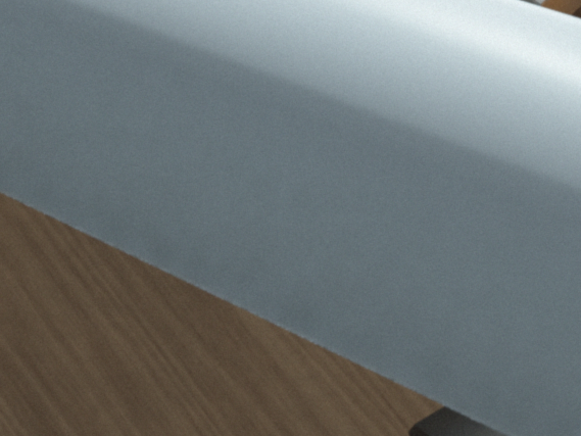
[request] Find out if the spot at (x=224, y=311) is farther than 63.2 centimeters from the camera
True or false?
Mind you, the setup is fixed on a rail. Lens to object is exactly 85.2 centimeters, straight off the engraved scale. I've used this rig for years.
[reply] true
